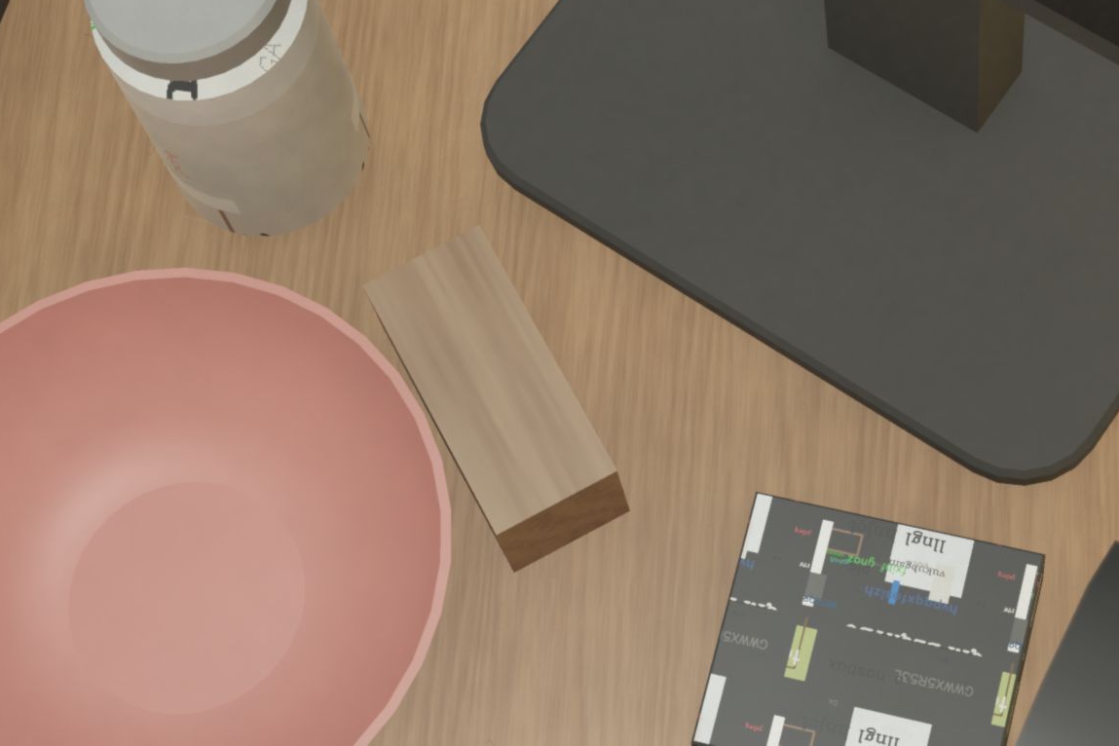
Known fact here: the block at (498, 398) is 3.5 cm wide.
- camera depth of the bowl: 77.3 cm
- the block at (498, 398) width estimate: 3.5 cm
